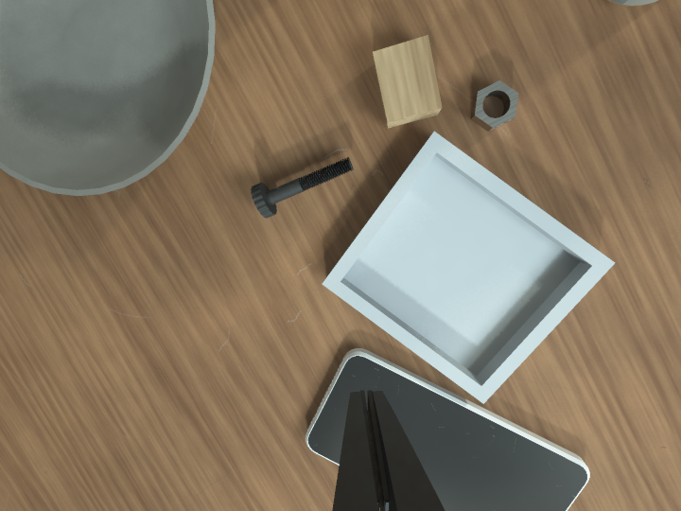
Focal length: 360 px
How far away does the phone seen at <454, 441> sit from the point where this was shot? roughly 21.1 centimetres
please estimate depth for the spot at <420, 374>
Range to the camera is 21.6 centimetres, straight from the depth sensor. 21.6 centimetres
